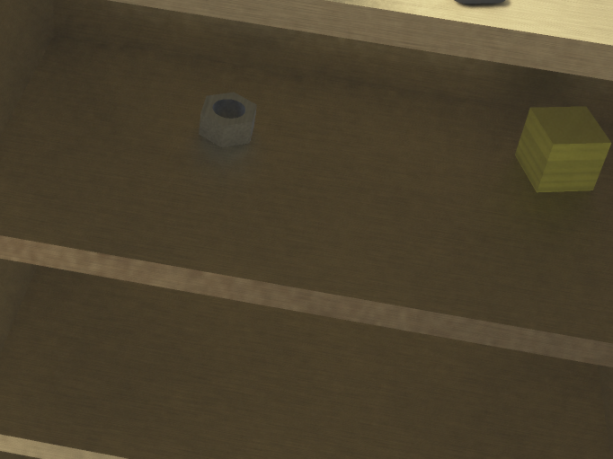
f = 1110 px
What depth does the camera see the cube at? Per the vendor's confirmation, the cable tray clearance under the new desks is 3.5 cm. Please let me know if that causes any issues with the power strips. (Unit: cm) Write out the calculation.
Physical span ≈ 4.5 cm
Endpoints: (516, 150), (608, 148)
Span in the image = √((608 - 516)² + (150 - 148)²) = 92 px
Distance = focal length × physical span / span in the image = 1110 × 4.5 / 92 = 54.3 cm
